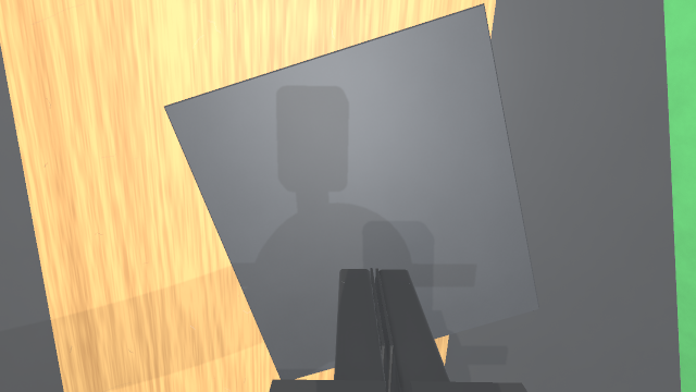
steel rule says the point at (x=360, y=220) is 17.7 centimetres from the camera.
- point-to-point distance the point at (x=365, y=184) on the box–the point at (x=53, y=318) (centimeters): 26.9
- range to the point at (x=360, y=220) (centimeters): 17.7
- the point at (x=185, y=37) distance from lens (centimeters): 21.8
